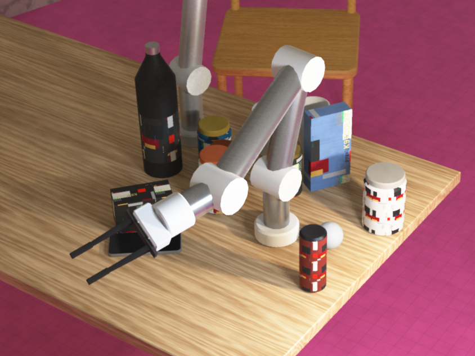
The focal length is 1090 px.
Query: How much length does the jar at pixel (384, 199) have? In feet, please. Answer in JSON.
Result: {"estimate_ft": 0.5}
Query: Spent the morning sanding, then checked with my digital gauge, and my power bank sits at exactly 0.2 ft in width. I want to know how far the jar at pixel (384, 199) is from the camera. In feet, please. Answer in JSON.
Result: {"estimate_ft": 7.3}
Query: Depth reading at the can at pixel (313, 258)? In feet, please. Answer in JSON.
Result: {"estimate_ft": 6.8}
